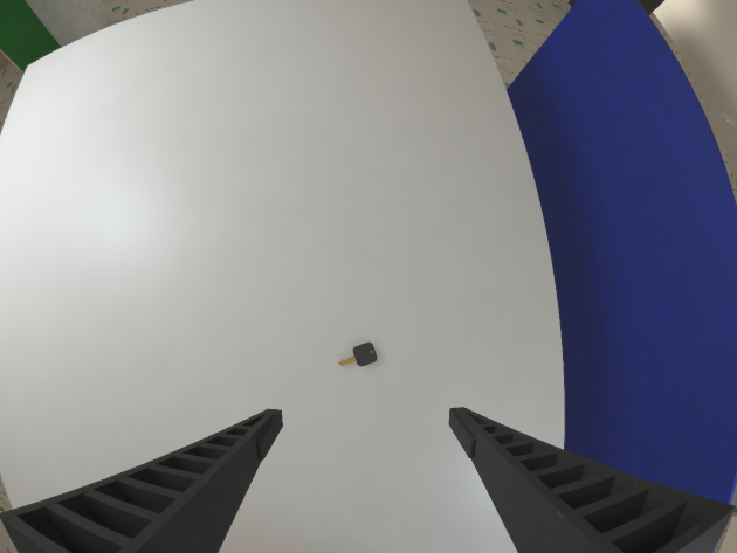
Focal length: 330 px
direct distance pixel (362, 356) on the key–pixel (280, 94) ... 333 mm
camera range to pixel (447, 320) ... 357 mm
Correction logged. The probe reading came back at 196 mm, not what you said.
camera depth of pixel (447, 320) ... 196 mm
